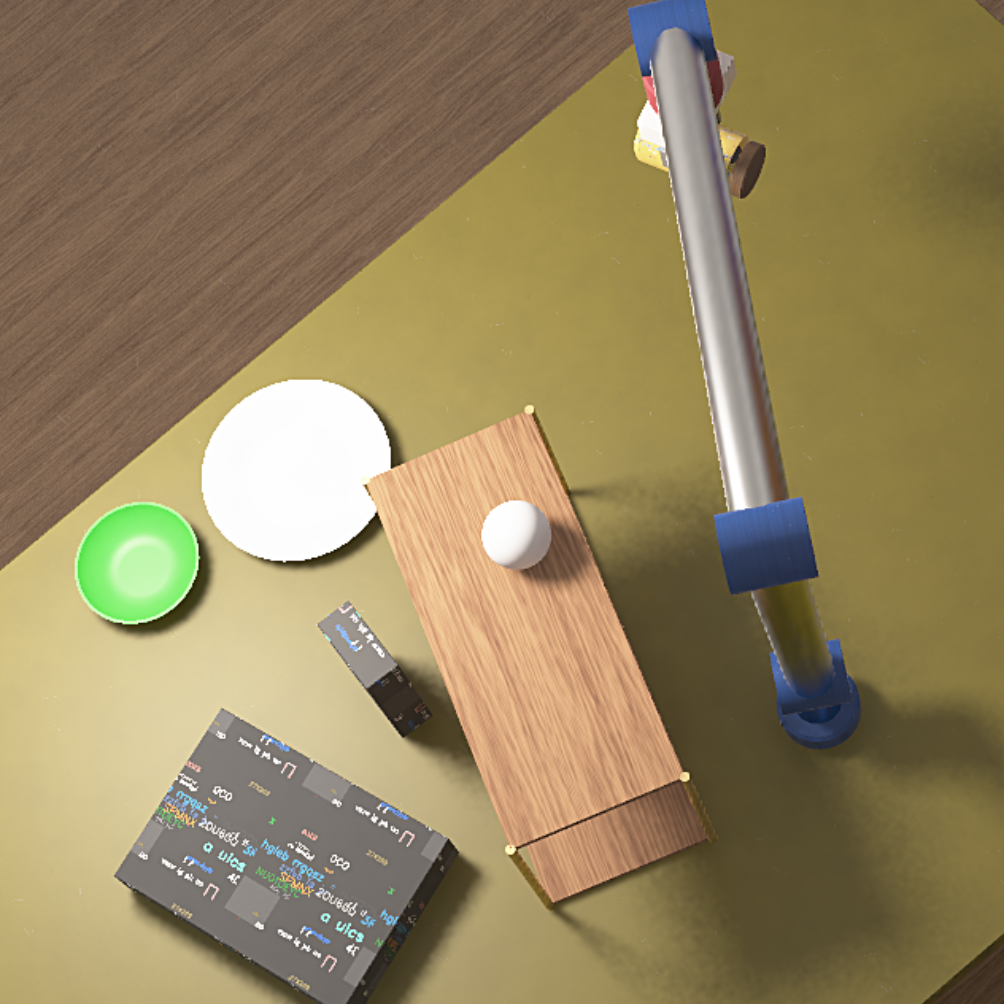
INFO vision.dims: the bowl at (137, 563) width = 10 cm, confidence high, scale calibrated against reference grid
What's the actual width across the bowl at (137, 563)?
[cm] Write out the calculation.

Physical span: about 10.0 cm, as given
Answer: 10.0 cm
